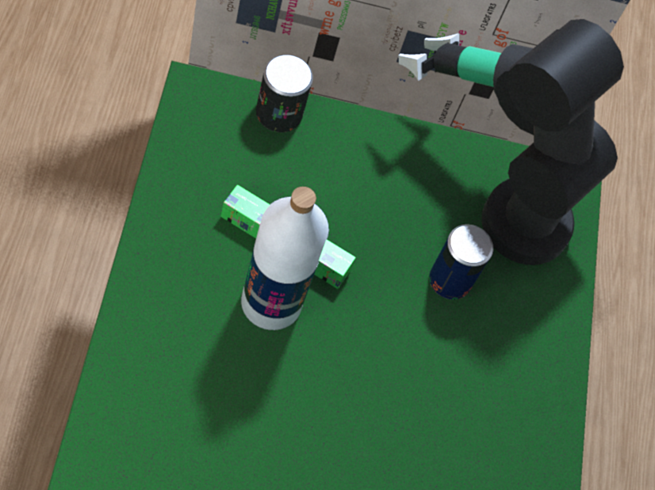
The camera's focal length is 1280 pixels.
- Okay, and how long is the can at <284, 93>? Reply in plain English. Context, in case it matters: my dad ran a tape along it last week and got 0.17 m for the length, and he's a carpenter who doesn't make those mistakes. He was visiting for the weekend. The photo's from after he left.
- The overall length of the can at <284, 93> works out to 0.17 m.
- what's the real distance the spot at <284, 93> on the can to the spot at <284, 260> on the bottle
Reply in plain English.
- A string stretched from the spot at <284, 93> on the can to the spot at <284, 260> on the bottle would measure 0.49 m.
